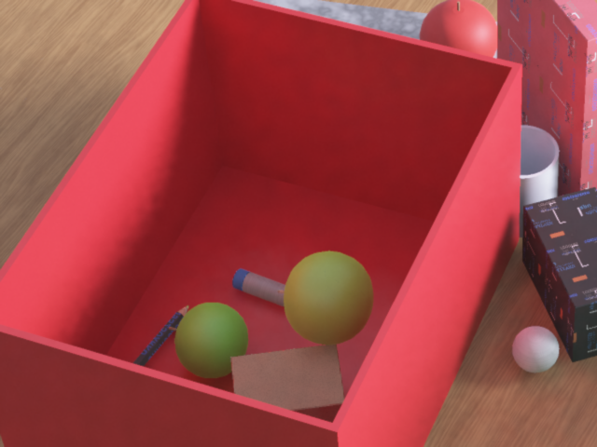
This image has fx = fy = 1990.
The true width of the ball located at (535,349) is 0.04 metres.
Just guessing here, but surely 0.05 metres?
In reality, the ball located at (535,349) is 0.04 metres wide.
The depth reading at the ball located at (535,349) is 1.68 metres.
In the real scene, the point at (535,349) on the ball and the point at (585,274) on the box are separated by 0.08 metres, point to point.
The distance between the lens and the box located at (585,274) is 1.68 metres.
